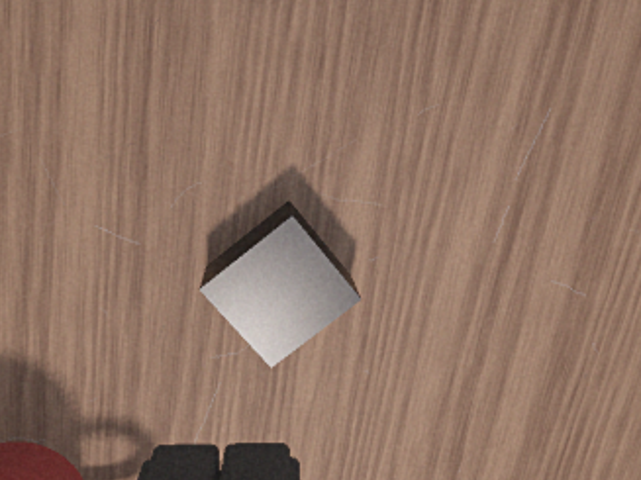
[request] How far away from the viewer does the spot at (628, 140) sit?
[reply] 11.4 in
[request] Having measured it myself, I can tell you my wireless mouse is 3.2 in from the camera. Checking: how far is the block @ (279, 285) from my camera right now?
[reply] 10.2 in
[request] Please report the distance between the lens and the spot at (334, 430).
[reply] 12.5 in
